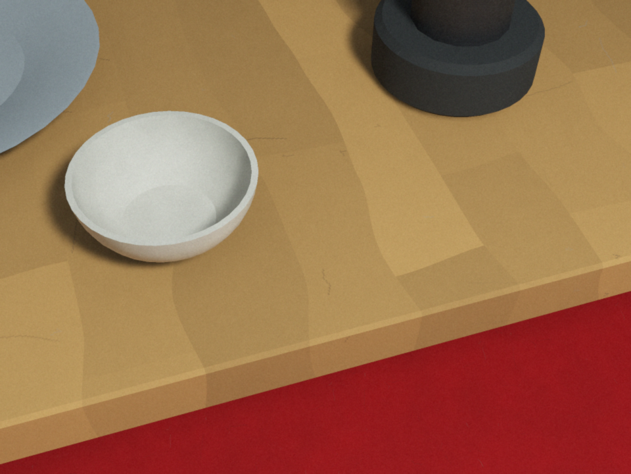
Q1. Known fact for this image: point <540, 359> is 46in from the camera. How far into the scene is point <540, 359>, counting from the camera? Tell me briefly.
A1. 46in, as you mentioned.

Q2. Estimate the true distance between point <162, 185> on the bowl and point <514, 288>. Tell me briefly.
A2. Straight line: 7in.

